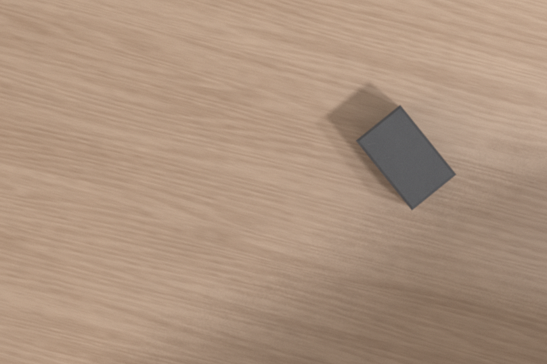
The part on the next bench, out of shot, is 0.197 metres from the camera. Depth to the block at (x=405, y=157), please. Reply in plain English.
Close to 0.57 metres.
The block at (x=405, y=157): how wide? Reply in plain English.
Probably around 0.027 metres.
